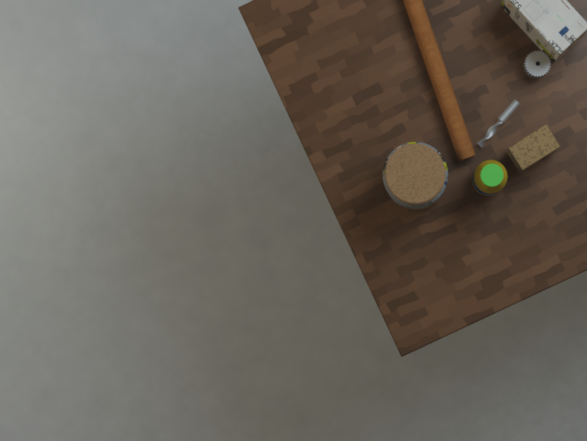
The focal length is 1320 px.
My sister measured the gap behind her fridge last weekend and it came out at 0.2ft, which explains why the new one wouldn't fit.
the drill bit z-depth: 6ft.
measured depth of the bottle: 5.7ft.
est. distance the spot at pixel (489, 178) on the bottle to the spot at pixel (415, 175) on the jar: 0.3ft.
